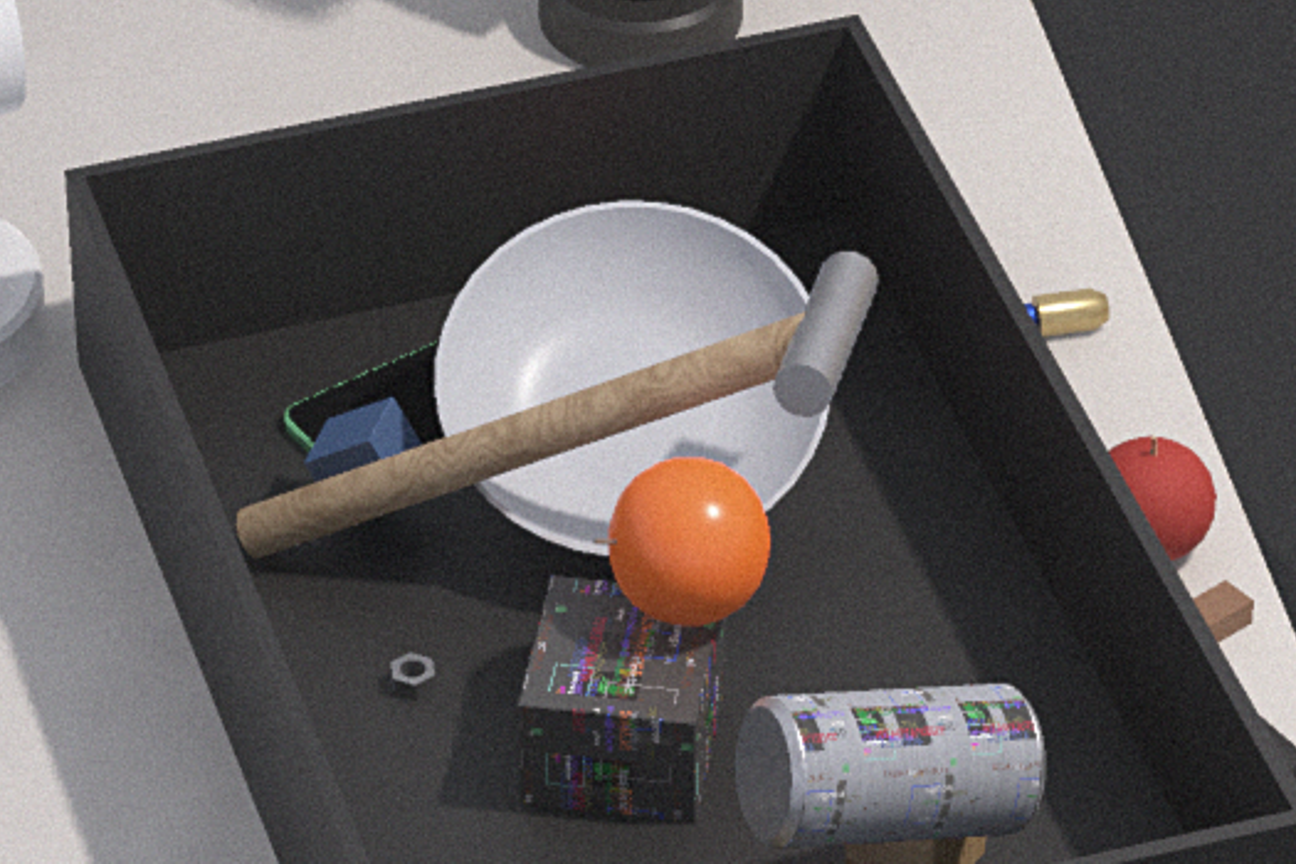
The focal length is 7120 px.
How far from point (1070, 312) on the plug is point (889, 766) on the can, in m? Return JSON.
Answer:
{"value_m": 0.45}
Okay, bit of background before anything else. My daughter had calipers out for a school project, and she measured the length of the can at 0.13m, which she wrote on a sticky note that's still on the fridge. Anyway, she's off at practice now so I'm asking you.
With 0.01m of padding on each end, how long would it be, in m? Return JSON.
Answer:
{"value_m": 0.15}
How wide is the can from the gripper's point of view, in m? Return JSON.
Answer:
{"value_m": 0.06}
